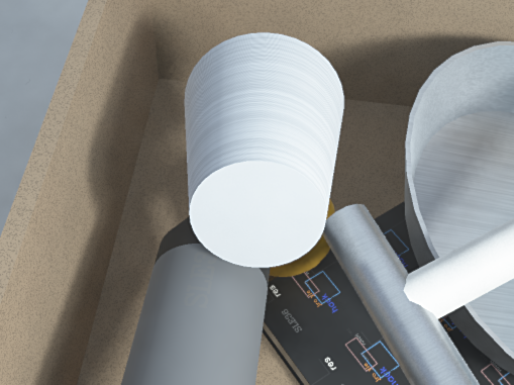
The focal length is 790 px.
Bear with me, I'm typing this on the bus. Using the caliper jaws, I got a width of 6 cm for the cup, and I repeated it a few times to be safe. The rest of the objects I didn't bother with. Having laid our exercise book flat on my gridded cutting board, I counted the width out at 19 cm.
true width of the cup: 6 cm
